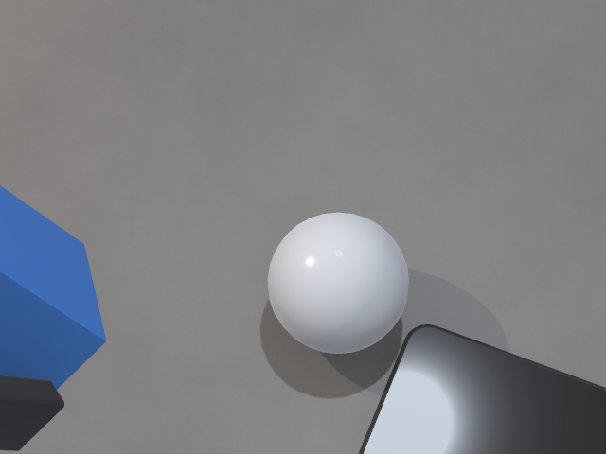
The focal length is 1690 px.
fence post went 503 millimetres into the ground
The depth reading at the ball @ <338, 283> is 650 millimetres.
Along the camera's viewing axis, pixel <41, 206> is 726 millimetres out.
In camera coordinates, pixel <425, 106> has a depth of 745 millimetres.
